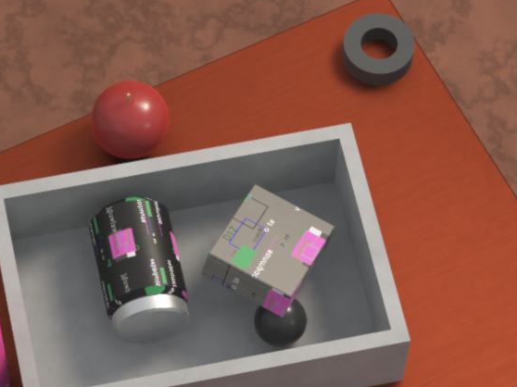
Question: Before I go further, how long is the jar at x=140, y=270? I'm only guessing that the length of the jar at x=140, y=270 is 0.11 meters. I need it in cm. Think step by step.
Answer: Distance: about 176.5 cm
Endpoints: (124, 199), (155, 340)
Size in pixels = sqrt((155 - 124)^2 + (340 - 199)^2) = 144 px
Focal length: about 2200 px
Actual size = distance * size in pixels / focal length = 176.5 * 144 / 2200 = 11.6 cm
